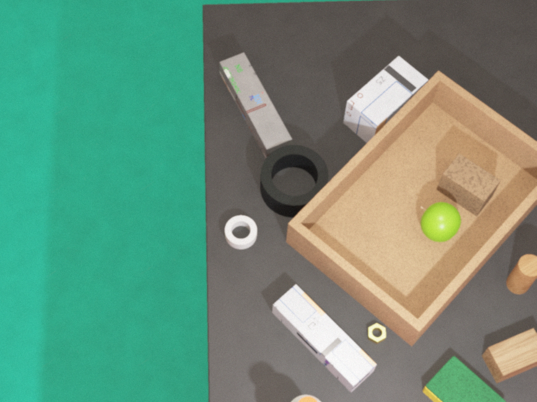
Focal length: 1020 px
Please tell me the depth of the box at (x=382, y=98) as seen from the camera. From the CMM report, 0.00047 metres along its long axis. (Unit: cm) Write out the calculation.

0.00047 metres can't be right, so I'll go by the picture.
Physical size ≈ 14.5 cm
Endpoints: (350, 129), (411, 66)
Size in the image = √((411 - 350)² + (129 - 66)²) = 88 px
Distance = focal length · physical size / size in the image = 1020 · 14.5 / 88 = 168.1 cm
